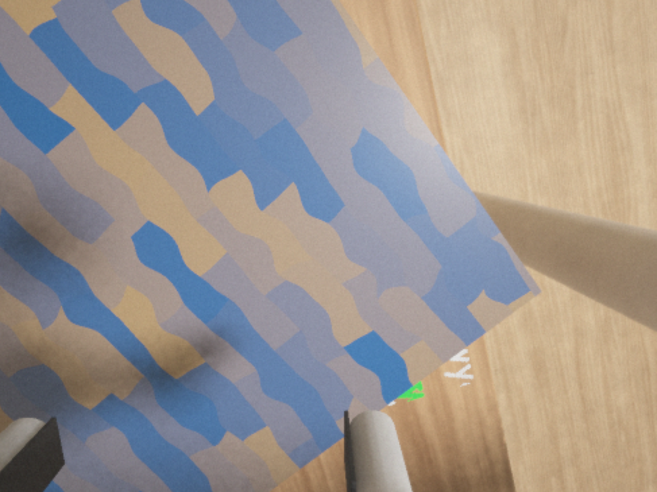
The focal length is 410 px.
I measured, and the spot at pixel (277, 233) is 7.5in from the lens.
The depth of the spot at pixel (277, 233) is 7.5in.
